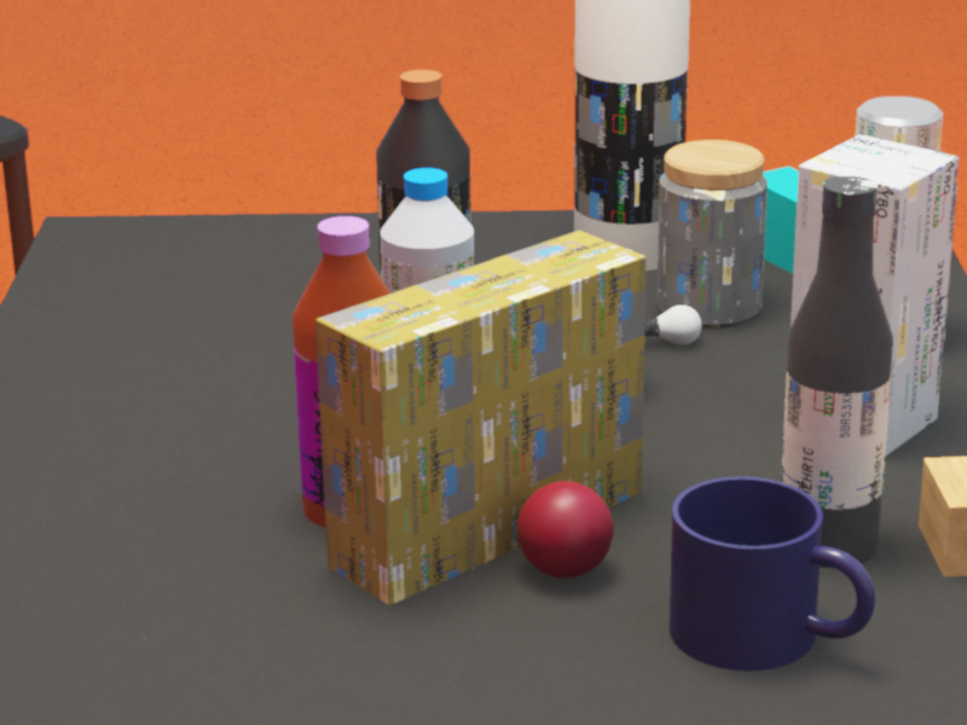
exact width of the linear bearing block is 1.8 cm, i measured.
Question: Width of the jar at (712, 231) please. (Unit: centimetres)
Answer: 7.7 cm

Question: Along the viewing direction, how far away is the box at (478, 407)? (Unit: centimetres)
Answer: 124.3 cm

